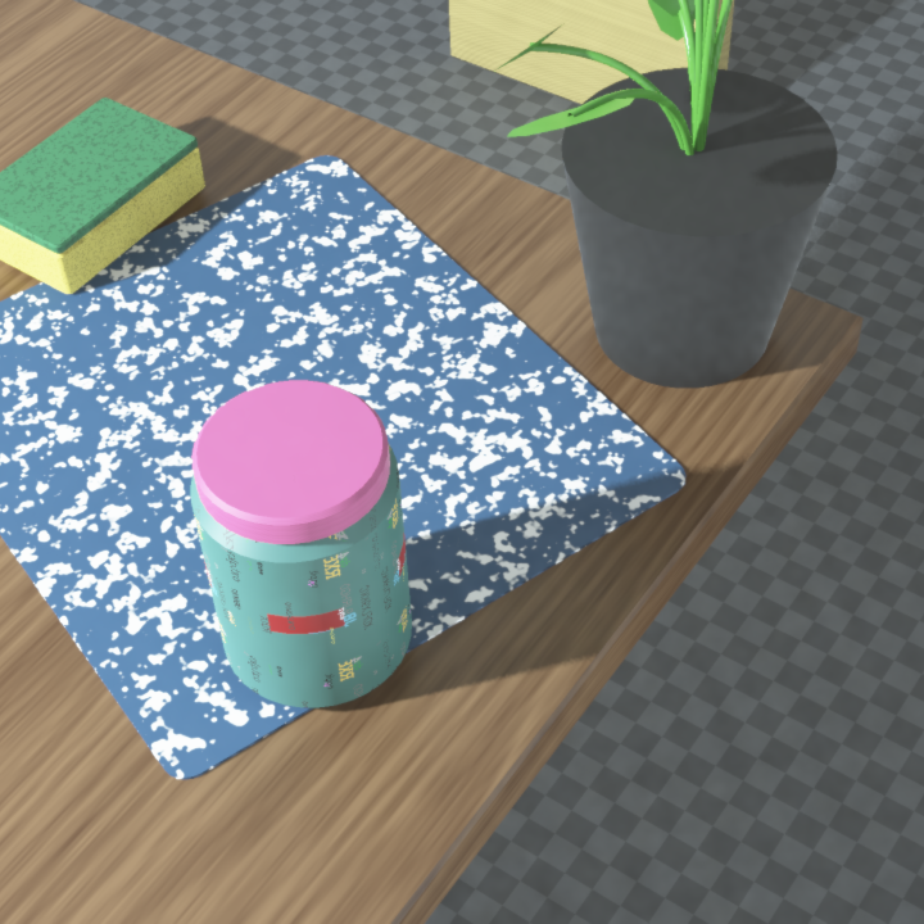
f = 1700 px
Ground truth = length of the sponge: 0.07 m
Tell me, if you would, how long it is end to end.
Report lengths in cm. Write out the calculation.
Physical size = 7.0 cm (your figure)
Answer: 7.0 cm
